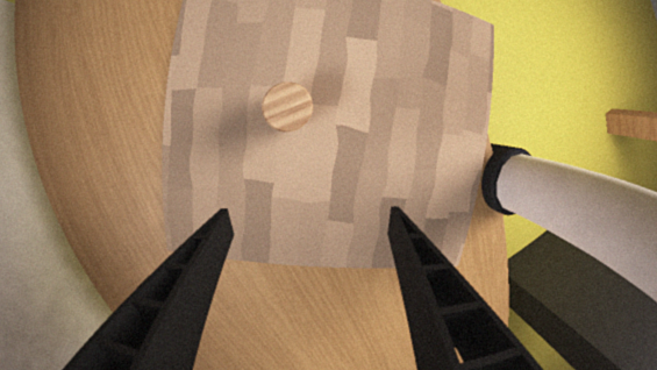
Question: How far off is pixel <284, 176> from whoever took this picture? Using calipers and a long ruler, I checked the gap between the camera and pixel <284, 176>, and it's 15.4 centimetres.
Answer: 15.4 centimetres

